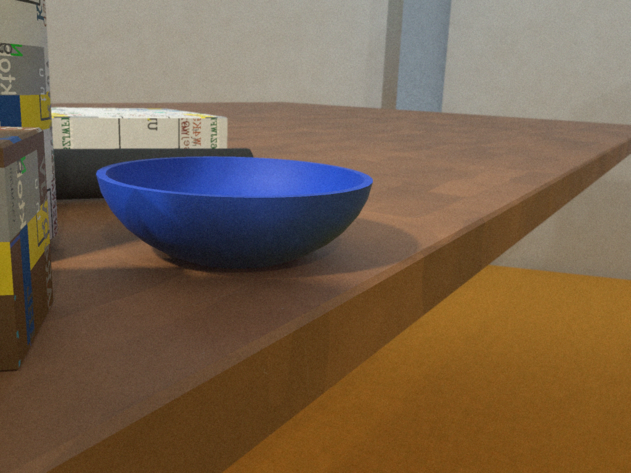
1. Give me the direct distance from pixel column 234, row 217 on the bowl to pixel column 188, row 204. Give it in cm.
1.4 cm
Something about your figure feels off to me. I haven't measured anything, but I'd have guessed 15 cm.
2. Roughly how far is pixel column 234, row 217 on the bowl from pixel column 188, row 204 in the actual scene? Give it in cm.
1.4 cm
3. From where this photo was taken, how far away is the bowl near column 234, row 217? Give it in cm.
18.4 cm
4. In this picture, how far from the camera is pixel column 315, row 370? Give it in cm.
18.3 cm
